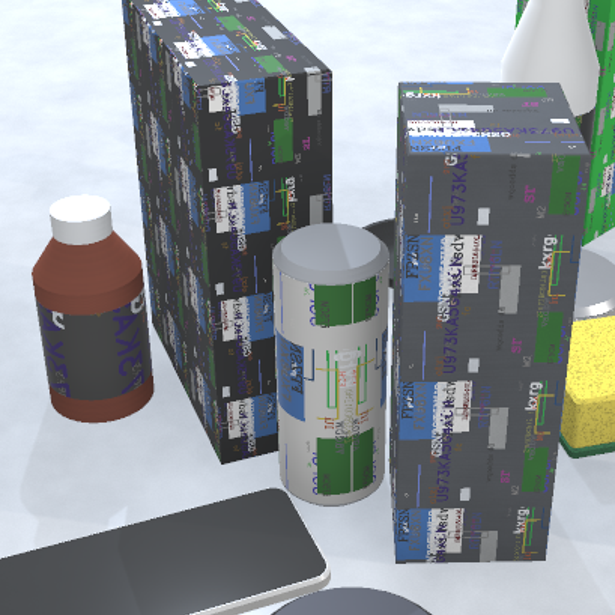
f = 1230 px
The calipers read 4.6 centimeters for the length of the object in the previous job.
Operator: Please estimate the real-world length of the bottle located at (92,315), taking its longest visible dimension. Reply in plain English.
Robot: The true length of the bottle located at (92,315), not its pixel size, is 12.2 centimeters.
